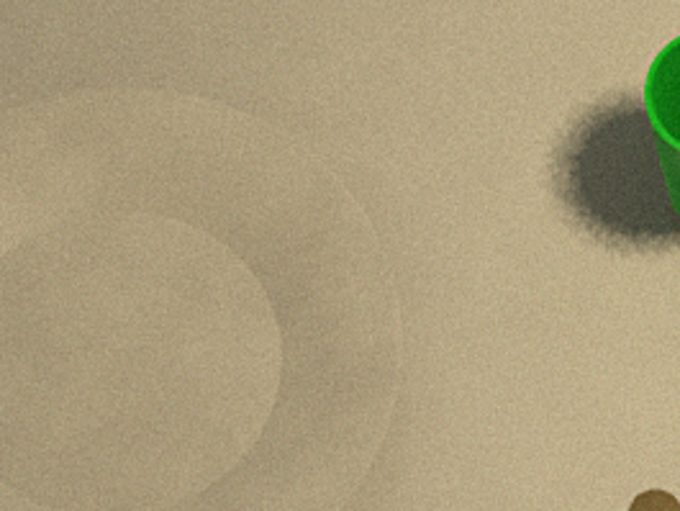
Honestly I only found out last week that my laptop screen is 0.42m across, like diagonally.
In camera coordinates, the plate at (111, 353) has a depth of 2.41m.
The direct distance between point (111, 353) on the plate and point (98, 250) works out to 0.05m.
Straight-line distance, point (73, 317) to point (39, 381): 0.03m.
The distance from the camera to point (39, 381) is 2.41m.
